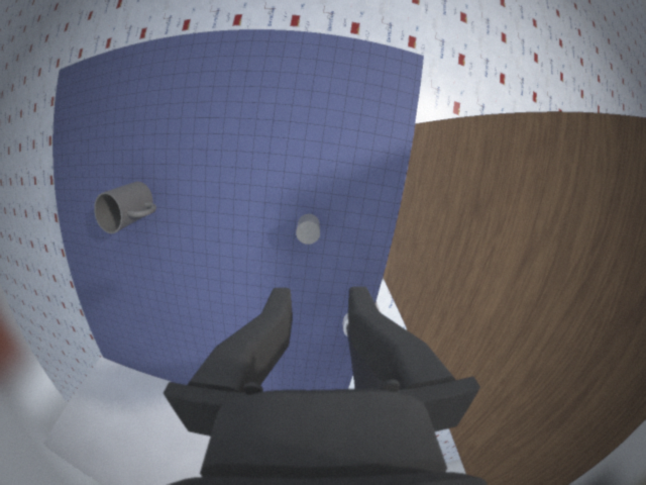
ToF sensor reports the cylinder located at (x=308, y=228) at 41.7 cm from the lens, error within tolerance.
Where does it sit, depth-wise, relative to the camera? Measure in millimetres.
417 mm
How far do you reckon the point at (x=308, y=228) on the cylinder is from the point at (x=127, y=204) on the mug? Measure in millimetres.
~322 mm
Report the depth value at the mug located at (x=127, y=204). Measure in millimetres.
~352 mm
